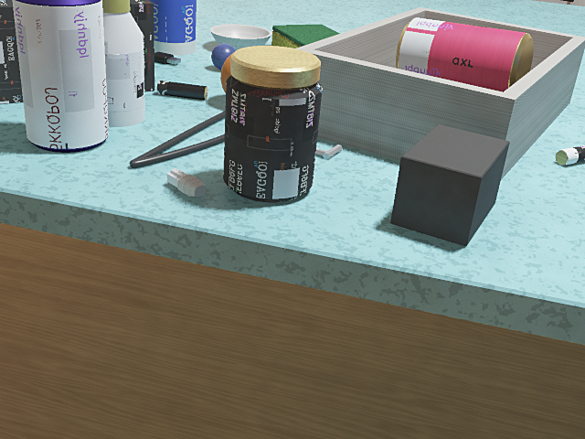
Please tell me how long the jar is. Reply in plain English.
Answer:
It measures roughly 114 mm.
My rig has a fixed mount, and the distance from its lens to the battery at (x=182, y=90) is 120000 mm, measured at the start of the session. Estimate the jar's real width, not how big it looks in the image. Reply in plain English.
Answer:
Close to 67 mm.
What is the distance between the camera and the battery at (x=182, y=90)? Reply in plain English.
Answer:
Roughly 703 mm. The 120000 mm figure must have the wrong number or unit.
